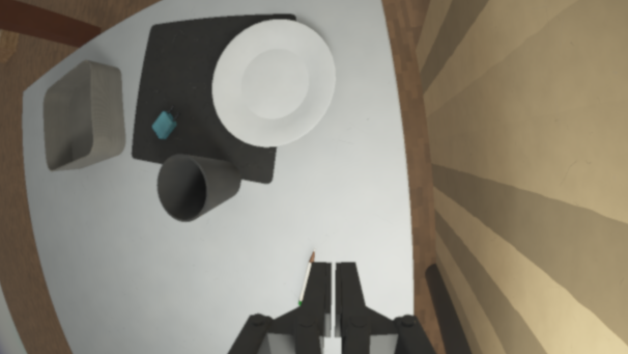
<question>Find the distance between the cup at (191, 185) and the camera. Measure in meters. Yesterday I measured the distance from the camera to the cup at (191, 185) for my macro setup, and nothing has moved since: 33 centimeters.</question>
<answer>0.33</answer>
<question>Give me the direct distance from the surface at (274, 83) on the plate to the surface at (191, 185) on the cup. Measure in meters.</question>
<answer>0.152</answer>
